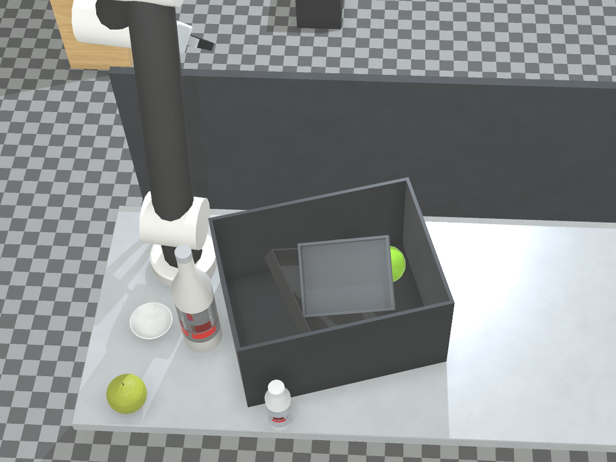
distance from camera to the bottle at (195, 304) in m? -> About 1.96 m.
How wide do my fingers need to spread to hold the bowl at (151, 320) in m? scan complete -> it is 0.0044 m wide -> Roughly 0.09 m. The 0.0044 m figure must have the wrong number or unit.
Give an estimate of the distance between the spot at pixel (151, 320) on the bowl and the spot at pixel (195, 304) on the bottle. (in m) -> About 0.22 m.
